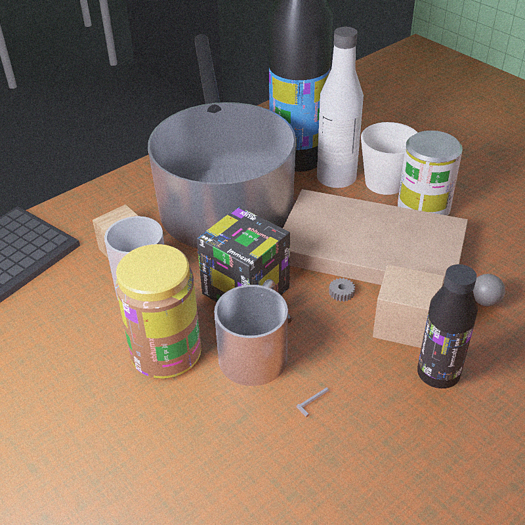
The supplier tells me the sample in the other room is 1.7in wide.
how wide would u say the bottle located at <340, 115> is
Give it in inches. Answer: ~2.3in.
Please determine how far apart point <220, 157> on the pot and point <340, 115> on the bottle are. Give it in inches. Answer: ~8.2in.
